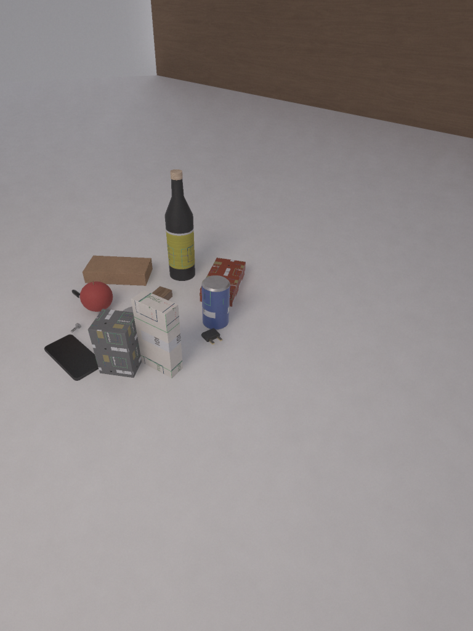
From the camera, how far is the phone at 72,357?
It's 806 millimetres away.

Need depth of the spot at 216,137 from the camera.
2451 millimetres, roughly.

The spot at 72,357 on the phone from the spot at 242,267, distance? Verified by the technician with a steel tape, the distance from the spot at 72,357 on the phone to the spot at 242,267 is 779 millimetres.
779 millimetres

